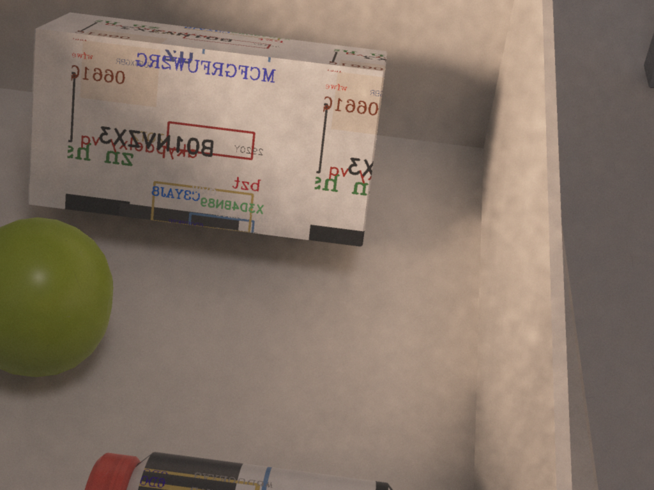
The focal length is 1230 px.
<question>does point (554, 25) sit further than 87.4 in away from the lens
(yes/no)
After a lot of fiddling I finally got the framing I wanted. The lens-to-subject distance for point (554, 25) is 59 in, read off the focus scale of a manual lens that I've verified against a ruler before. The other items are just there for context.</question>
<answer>no</answer>
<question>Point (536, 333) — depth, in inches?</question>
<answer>12.9</answer>
